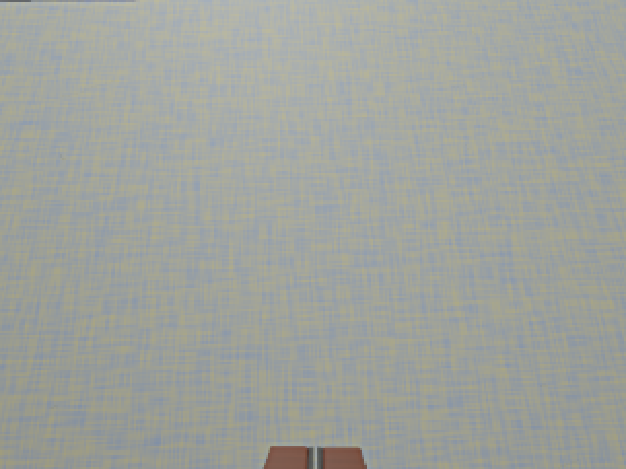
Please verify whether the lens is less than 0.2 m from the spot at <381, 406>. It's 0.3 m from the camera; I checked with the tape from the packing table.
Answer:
no
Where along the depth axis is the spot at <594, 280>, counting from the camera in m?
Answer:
0.334
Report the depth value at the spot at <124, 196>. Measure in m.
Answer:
0.362
